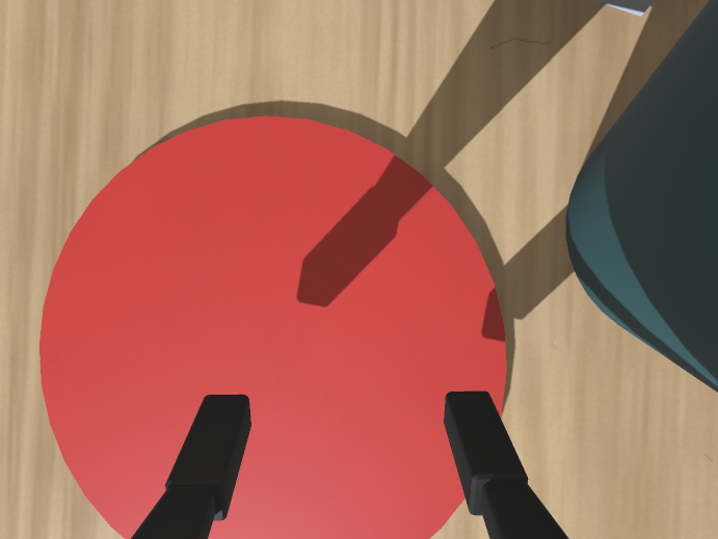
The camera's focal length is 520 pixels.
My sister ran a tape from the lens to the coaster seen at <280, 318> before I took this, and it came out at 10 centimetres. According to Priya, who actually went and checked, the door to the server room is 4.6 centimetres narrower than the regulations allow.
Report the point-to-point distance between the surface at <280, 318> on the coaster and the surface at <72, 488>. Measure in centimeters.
6 centimetres

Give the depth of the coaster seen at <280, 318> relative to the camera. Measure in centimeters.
10 centimetres

